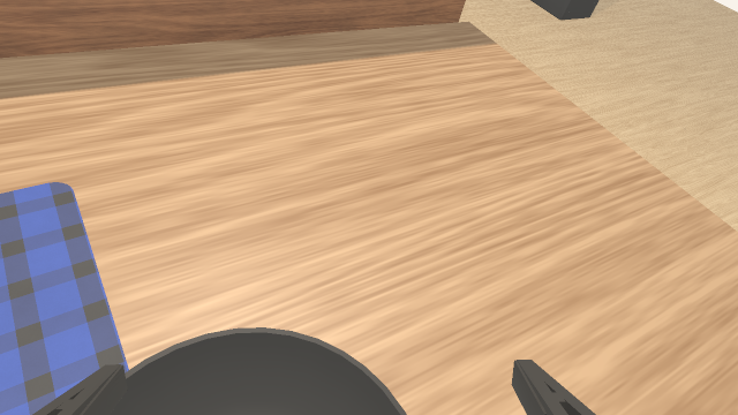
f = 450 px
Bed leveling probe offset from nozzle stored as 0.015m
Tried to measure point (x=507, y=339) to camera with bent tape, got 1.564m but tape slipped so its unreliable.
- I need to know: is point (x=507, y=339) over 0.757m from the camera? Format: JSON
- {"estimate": false}
